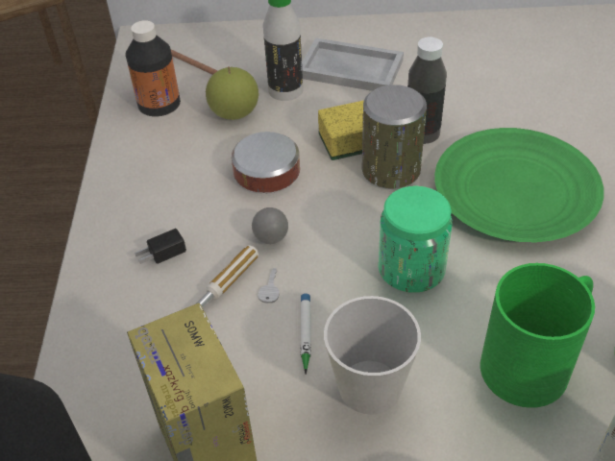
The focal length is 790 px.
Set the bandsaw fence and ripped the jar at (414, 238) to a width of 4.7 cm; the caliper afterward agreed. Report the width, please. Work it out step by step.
Physical span ≈ 4.7 cm (from the question)
Answer: 4.7 cm
